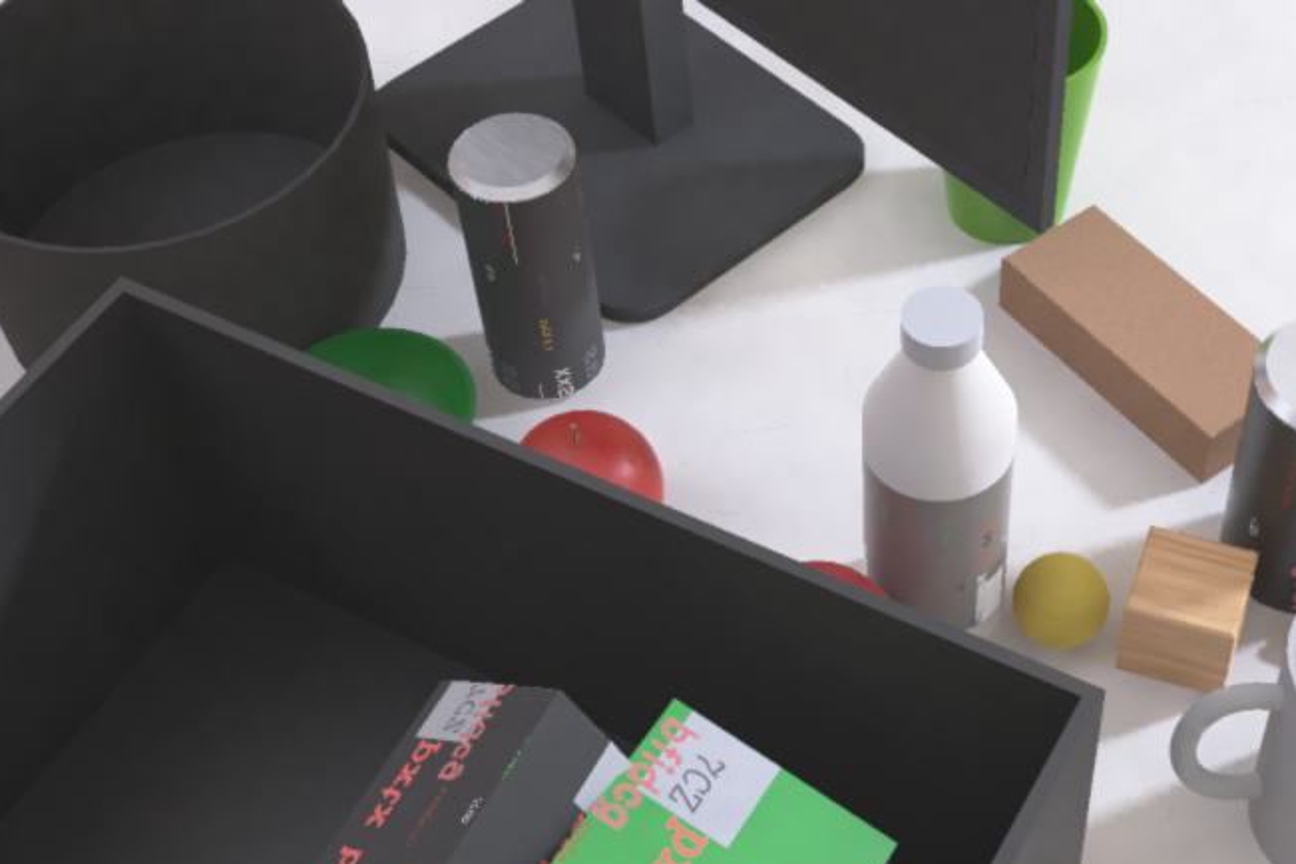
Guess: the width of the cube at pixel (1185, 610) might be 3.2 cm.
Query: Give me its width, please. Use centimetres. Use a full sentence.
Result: The true width of the cube at pixel (1185, 610) is 4.5 cm.
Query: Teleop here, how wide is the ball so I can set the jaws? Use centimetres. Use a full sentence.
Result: The span of the ball from edge to edge is 3.8 cm.
